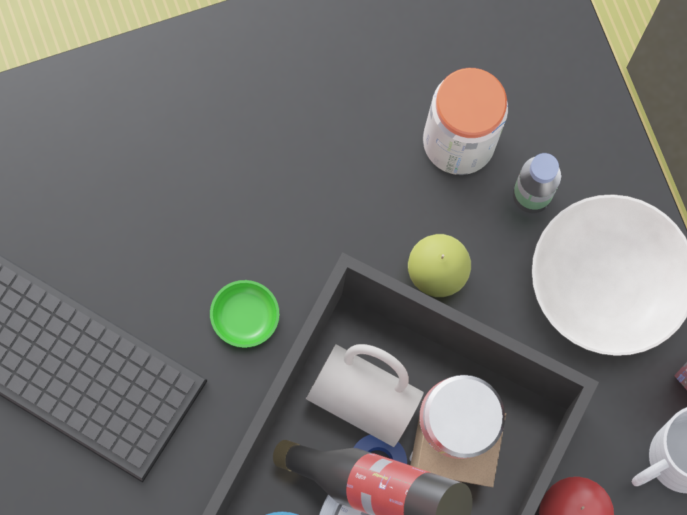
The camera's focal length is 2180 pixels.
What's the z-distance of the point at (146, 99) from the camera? 8 ft
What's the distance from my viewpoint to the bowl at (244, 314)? 7.8 ft
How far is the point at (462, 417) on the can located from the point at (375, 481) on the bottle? 0.4 ft
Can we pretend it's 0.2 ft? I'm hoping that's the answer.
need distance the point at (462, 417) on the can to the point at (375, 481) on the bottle 0.4 ft
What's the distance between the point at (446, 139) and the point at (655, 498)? 1.5 ft
